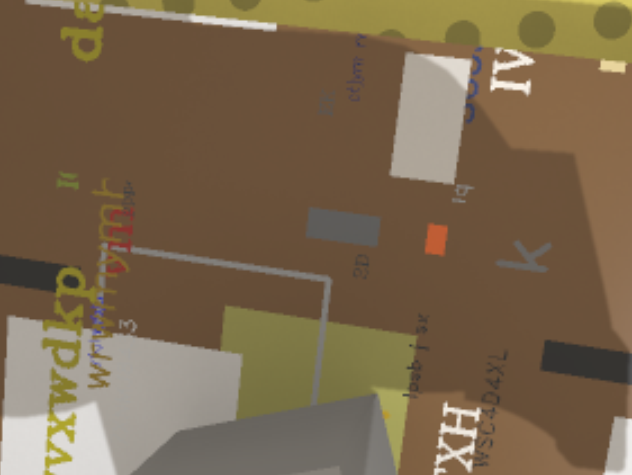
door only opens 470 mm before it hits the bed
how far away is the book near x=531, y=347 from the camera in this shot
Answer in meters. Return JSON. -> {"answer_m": 0.162}
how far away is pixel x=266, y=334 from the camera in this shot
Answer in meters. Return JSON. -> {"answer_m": 0.171}
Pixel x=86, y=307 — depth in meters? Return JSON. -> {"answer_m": 0.177}
